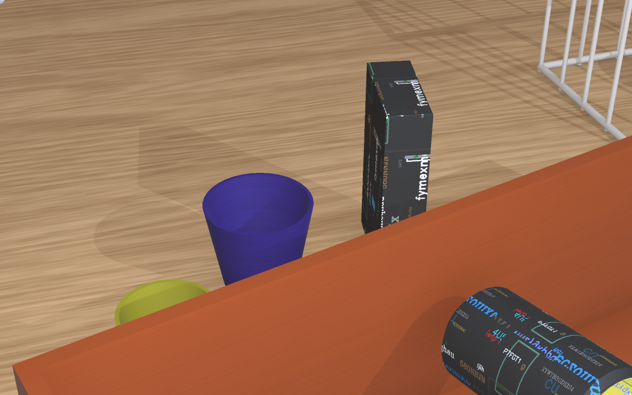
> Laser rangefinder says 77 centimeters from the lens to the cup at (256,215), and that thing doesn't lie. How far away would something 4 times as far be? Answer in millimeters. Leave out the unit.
3080
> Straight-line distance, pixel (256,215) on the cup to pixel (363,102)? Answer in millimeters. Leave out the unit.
246
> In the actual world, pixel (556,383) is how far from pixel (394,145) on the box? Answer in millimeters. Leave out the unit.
218
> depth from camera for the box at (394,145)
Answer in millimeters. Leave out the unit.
693
